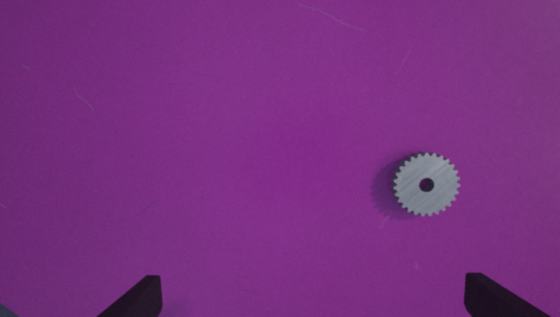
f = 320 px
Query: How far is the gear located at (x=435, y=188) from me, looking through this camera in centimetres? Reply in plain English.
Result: It's 18.3 centimeters away.
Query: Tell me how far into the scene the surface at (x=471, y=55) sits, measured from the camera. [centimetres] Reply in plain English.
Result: 17.9 centimeters from the camera.
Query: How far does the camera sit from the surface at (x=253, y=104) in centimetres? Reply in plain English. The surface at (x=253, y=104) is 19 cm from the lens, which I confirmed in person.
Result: You said it's 19 centimeters.
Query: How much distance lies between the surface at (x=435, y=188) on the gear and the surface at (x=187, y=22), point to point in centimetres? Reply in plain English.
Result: Straight line: 17.5 centimeters.
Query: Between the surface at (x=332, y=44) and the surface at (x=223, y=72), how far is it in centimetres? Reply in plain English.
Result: Straight line: 6.6 centimeters.
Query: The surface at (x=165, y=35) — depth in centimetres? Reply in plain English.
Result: That's 18.7 centimeters.
